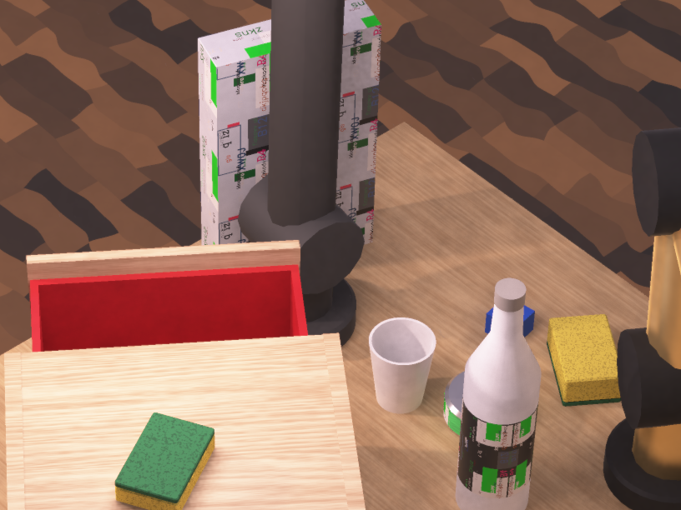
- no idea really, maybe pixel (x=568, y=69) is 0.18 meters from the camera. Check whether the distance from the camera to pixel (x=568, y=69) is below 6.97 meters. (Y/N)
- Y
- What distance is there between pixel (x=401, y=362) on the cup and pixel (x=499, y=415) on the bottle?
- 0.26 meters
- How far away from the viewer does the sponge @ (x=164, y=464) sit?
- 2.37 meters
